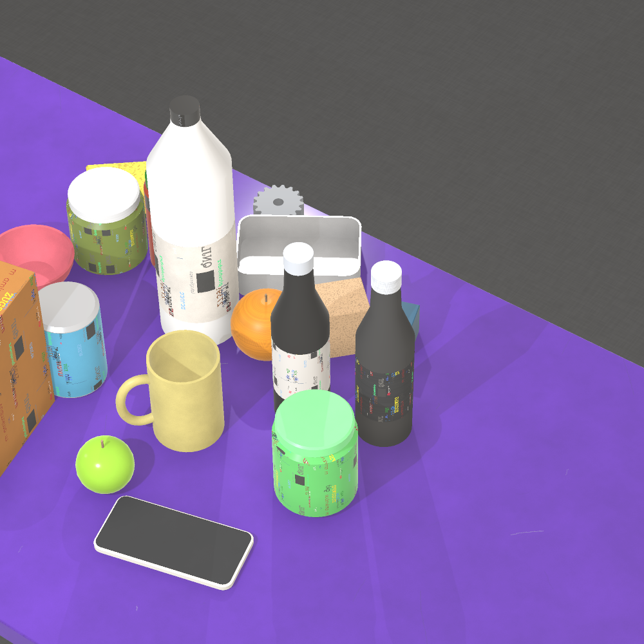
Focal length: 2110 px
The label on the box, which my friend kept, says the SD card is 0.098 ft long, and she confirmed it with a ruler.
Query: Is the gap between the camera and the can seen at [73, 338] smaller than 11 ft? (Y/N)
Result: Y
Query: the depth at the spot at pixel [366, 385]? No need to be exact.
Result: Roughly 7 ft.
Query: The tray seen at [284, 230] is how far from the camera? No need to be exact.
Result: Close to 8 ft.
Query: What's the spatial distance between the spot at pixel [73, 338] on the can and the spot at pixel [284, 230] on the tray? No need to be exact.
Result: About 1 ft, straight-line.
